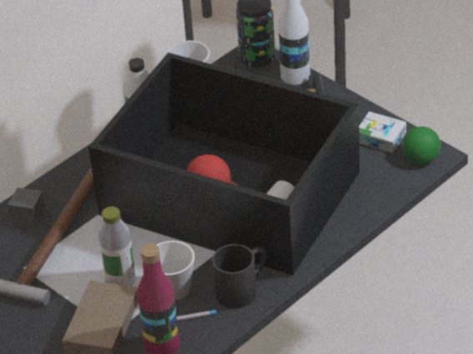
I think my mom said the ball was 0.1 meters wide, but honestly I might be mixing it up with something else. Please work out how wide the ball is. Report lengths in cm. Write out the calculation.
Distance ≈ 317.8 cm
Edge pixels: (403, 144), (440, 144)
Size in pixels = 440 − 403 = 37 px
Focal length ≈ 1670 px
True size = distance × size in pixels / focal length = 317.8 × 37 / 1670 = 7.0 cm
